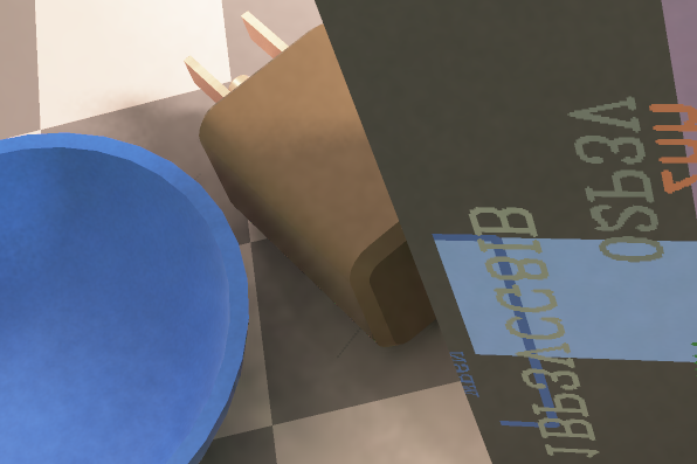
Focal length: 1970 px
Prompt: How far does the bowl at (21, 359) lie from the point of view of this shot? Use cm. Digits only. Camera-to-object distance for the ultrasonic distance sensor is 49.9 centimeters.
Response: 33.1

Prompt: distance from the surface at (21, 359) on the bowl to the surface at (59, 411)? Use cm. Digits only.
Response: 1.3

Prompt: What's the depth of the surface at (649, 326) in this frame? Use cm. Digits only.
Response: 22.8

